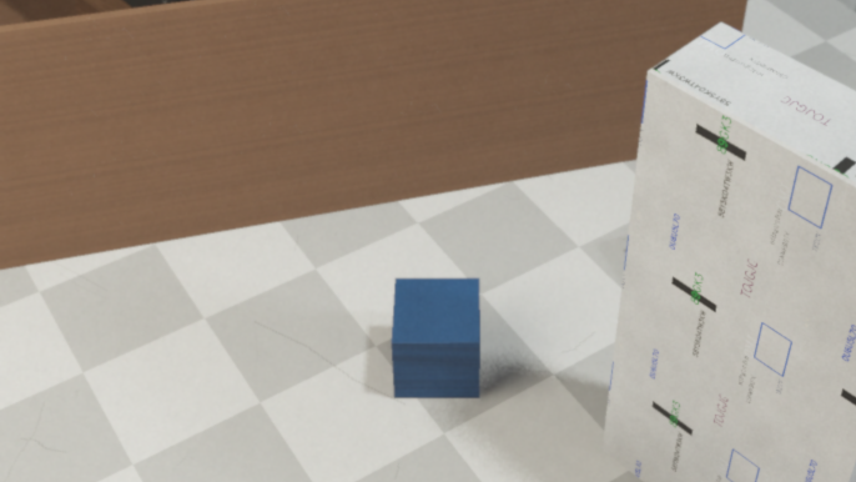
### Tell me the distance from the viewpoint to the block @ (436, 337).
about 472 mm

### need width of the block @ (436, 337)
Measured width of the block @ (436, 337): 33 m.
I think there's been a mix-up: it looks like 33 mm, not 33 m.

